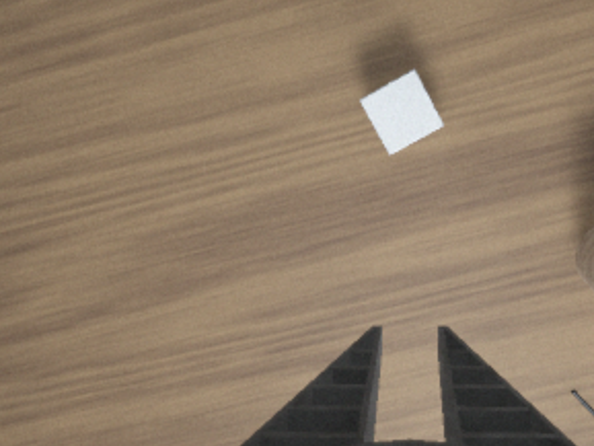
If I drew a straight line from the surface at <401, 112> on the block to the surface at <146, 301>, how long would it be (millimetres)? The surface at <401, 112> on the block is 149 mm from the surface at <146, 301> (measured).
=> 149 mm
